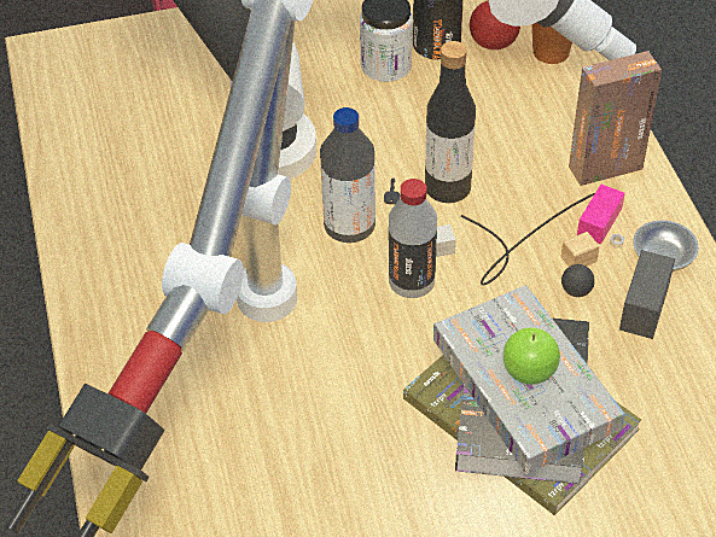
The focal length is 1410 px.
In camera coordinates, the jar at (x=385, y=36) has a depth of 6 ft.
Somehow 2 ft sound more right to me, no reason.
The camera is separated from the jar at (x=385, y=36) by 6 ft.
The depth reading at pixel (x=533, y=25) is 6 ft.
